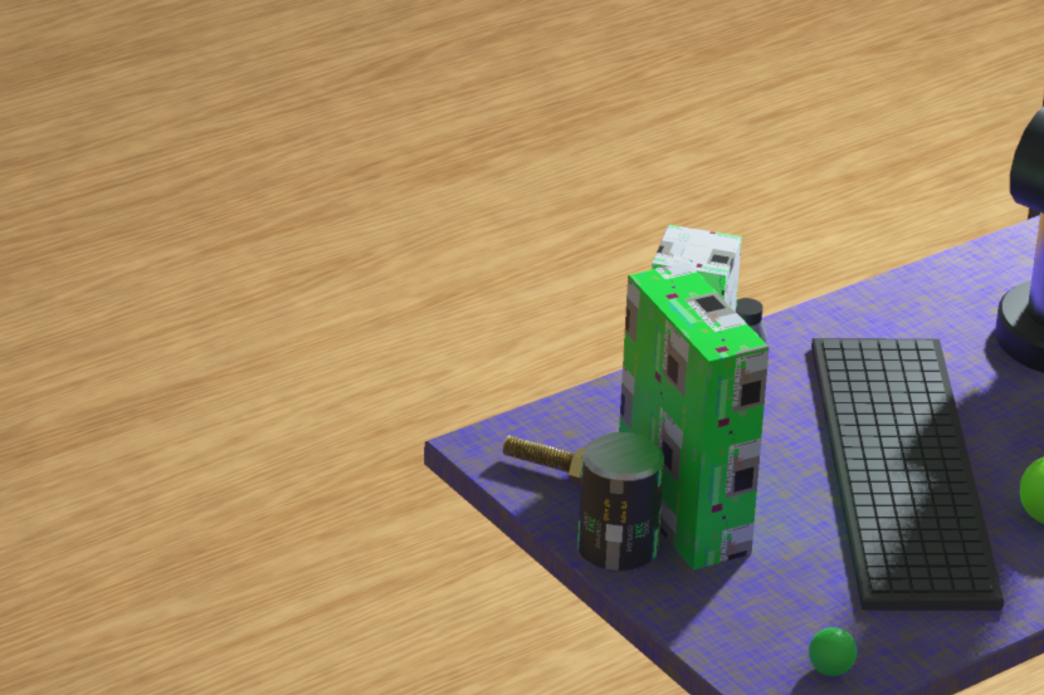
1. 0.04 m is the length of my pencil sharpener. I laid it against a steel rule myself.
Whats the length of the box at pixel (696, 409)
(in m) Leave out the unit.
0.26
